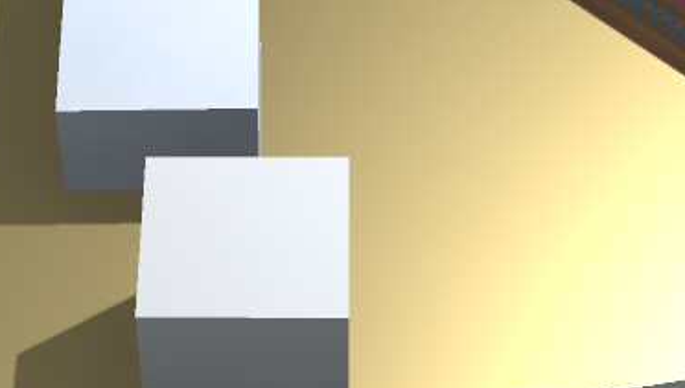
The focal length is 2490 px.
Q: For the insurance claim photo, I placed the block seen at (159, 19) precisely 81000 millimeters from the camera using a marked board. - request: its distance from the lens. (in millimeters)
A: I think there's been a mix-up: it looks like 476 millimeters, not 81000 millimeters.
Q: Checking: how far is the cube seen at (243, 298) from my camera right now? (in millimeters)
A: Approximately 415 millimeters
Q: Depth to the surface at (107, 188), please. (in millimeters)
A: Approximately 477 millimeters
